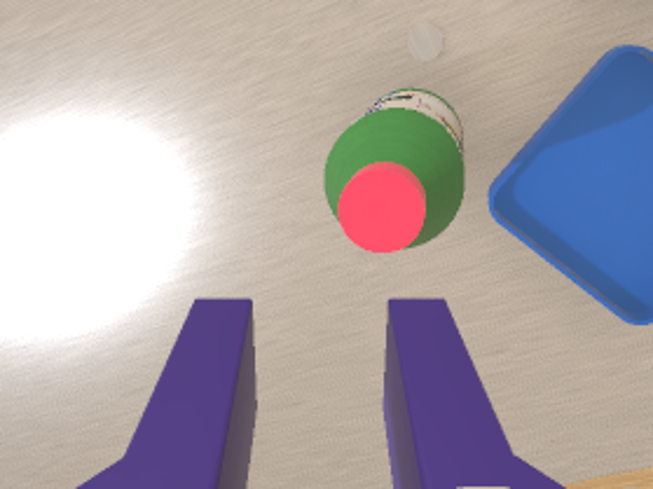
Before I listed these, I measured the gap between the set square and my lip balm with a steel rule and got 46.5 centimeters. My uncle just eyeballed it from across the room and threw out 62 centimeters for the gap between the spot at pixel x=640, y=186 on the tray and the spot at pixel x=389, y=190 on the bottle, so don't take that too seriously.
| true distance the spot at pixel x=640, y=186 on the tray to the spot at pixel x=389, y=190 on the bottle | 18.7 centimeters |
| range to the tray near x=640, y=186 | 34.4 centimeters |
